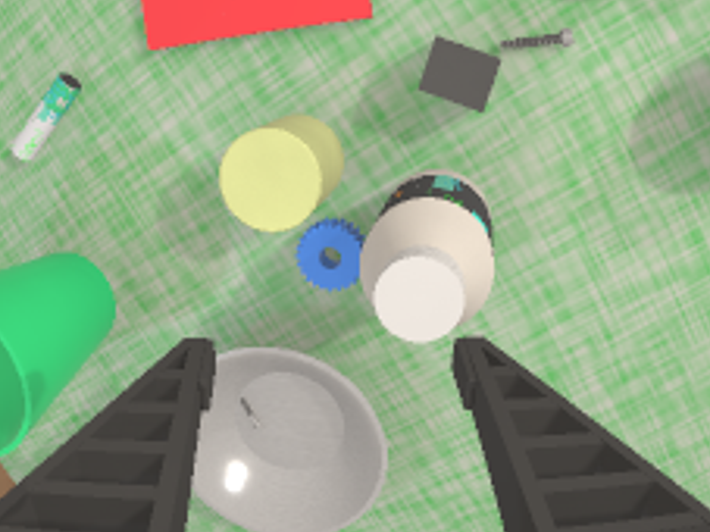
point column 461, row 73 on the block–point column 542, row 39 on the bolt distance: 5 cm
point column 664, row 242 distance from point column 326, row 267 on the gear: 16 cm
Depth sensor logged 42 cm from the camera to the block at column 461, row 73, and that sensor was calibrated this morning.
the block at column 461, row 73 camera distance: 42 cm
